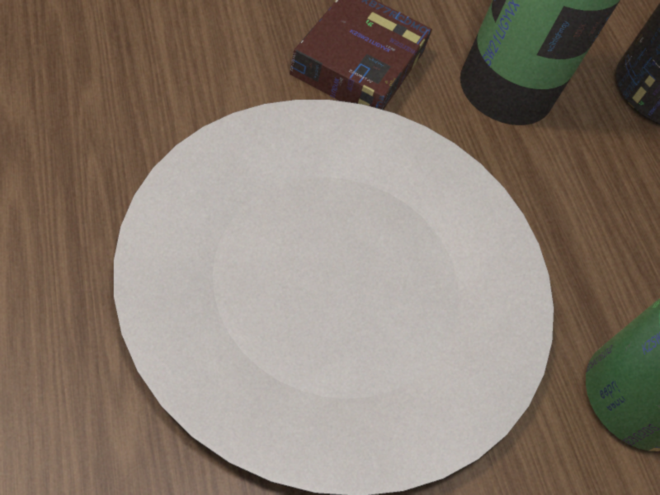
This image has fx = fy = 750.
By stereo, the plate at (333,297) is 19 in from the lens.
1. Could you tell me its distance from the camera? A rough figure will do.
19 in.
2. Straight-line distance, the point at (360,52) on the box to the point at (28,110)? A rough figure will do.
9 in.
